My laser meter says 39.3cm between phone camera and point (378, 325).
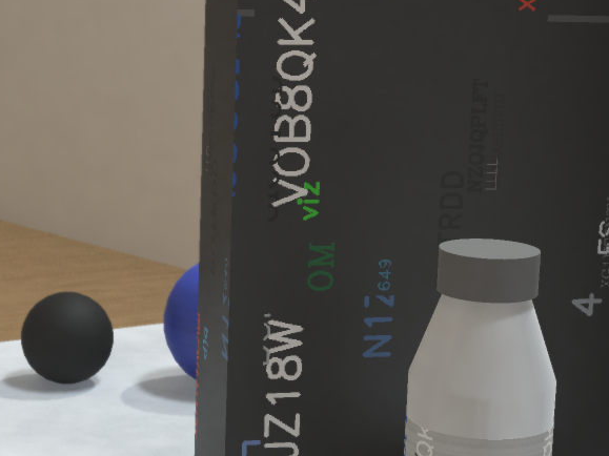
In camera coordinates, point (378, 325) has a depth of 39.3cm.
